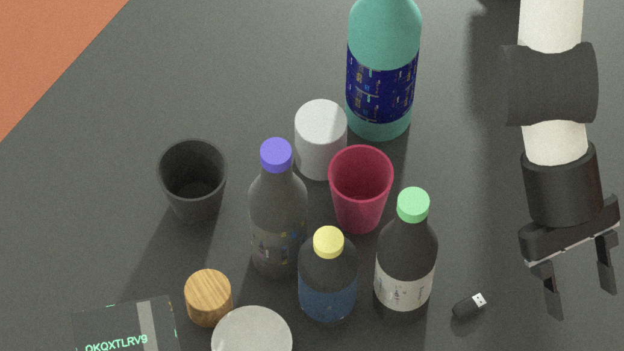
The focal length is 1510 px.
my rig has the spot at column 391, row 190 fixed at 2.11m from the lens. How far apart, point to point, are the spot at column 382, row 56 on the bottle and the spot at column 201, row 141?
Approximately 0.28m
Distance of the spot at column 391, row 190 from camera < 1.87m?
No
